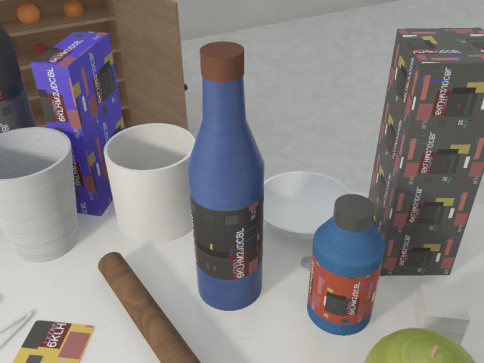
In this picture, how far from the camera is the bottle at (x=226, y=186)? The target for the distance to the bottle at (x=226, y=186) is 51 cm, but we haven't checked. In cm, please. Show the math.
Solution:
Real size ≈ 5.7 cm
Opposite edges: (188, 176), (263, 176)
Size in pixels = 263 − 188 = 75 px
Focal length ≈ 510 px
Depth = focal length × real size / size in pixels = 510 × 5.7 / 75 = 38.8 cm
